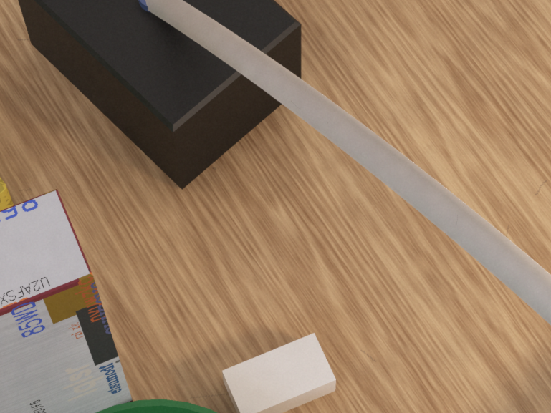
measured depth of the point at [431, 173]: 800 millimetres
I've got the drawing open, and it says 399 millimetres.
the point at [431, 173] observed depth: 399 millimetres
